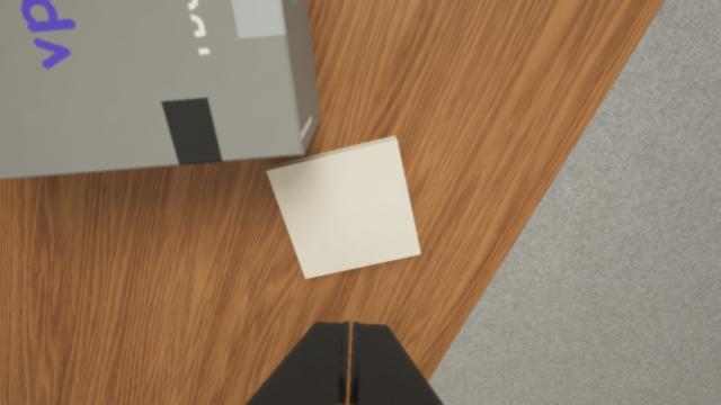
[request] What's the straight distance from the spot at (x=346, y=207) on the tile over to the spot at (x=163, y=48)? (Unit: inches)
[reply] Looks like 4 inches.
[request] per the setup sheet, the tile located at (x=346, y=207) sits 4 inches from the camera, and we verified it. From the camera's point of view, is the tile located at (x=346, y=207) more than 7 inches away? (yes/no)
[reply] no
